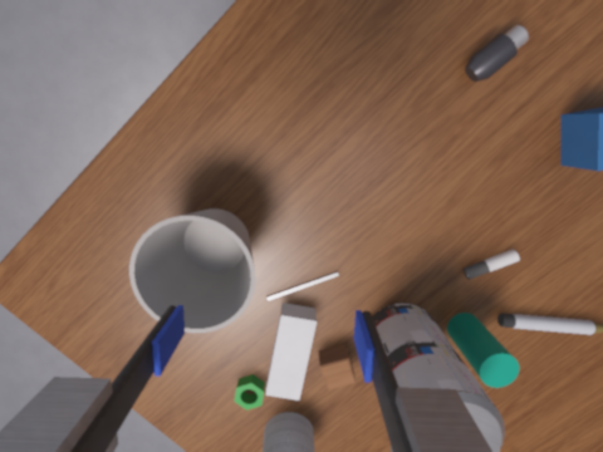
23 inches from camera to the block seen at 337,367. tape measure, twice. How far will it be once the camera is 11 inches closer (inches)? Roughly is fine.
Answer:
12 inches
